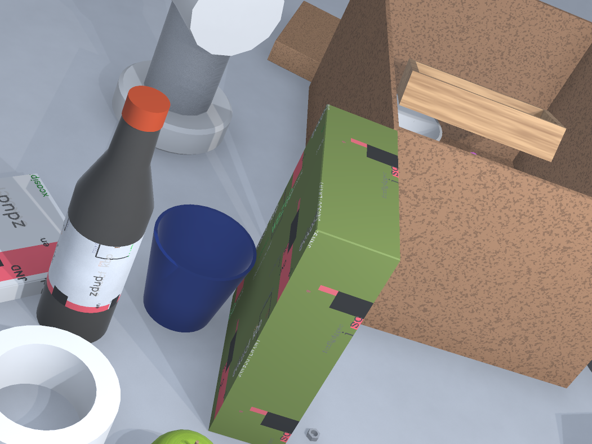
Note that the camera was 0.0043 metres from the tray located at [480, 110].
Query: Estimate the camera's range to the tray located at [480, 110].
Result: Roughly 0.991 metres. The 0.0043 metres figure must have the wrong number or unit.
